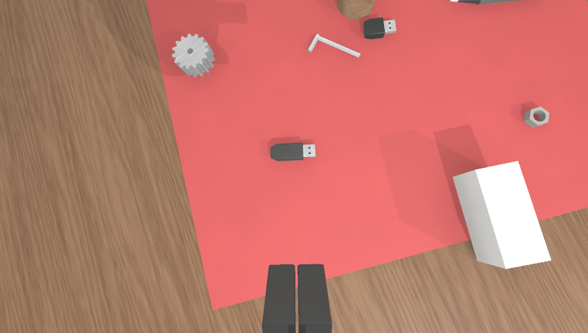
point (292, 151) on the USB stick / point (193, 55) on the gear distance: 141 millimetres
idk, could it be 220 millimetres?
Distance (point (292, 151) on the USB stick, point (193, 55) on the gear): 141 millimetres
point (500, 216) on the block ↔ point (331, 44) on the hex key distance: 221 millimetres
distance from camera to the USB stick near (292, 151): 302 millimetres
